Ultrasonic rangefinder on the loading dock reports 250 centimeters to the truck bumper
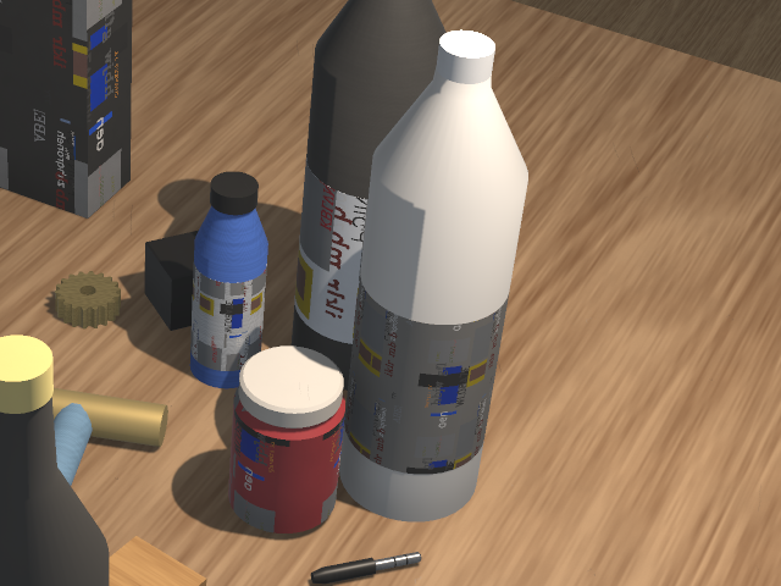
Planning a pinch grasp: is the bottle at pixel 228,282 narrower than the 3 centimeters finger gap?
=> no
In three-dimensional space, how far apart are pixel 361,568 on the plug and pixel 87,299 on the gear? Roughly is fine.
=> around 30 centimeters
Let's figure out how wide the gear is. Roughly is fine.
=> around 4 centimeters
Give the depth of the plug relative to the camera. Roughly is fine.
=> around 106 centimeters
